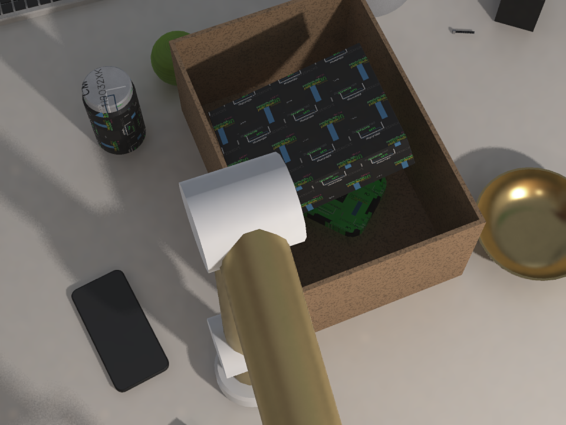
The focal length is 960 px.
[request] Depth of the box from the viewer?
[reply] 1.143 m
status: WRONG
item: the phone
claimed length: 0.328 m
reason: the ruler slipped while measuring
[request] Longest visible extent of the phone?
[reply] 0.154 m
